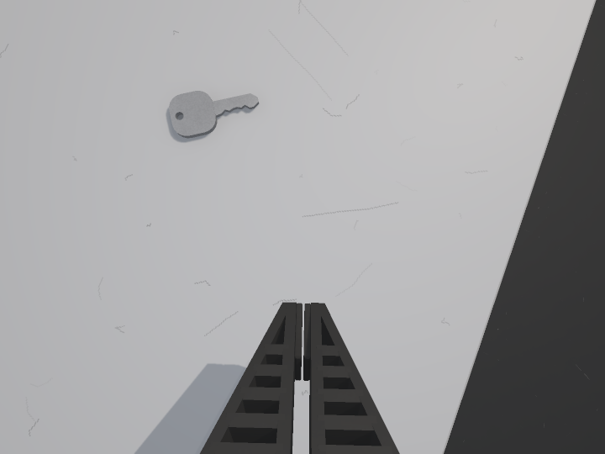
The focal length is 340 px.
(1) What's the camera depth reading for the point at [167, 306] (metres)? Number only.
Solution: 0.162
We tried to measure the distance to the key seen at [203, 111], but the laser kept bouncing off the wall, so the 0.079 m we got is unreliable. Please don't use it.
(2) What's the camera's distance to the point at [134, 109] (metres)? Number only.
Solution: 0.168
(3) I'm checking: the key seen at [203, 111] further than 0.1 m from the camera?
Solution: Yes.
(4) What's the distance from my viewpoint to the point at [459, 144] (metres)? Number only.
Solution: 0.173
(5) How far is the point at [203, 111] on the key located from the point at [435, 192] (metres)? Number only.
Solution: 0.12
